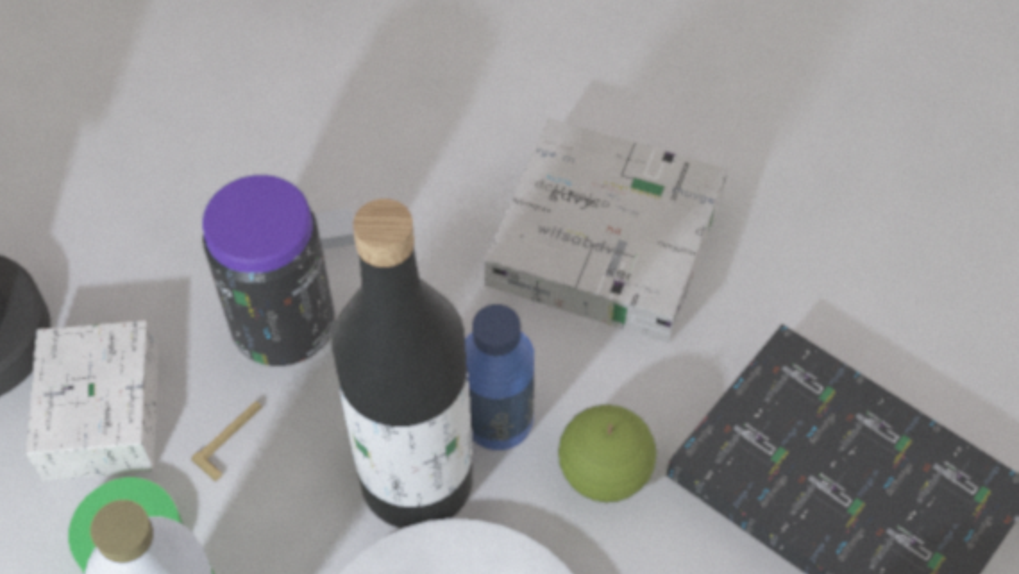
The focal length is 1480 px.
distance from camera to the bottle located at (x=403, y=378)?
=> 31.8 inches
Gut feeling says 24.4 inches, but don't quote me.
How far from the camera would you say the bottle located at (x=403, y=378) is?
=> 31.8 inches
